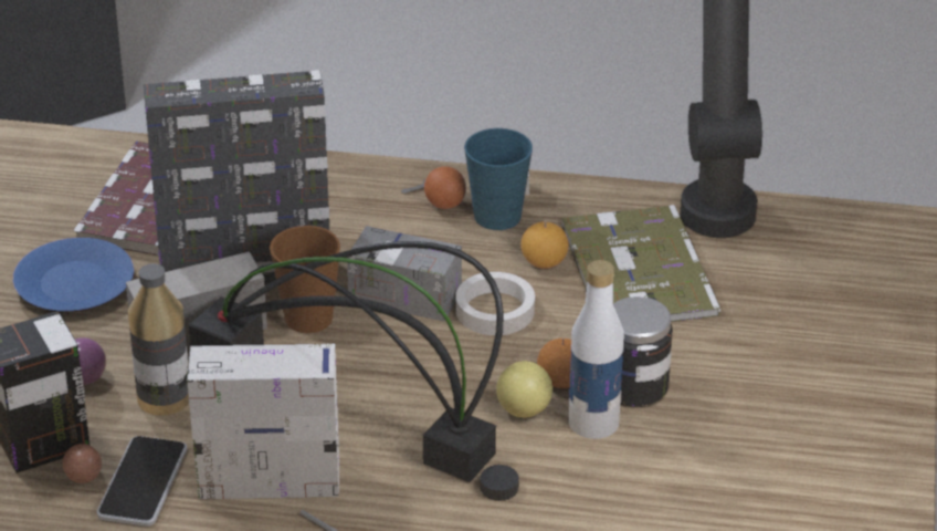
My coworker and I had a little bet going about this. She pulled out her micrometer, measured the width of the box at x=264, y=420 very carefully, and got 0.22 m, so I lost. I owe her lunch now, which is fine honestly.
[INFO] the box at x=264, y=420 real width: 0.22 m.
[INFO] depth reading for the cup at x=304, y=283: 4 m.
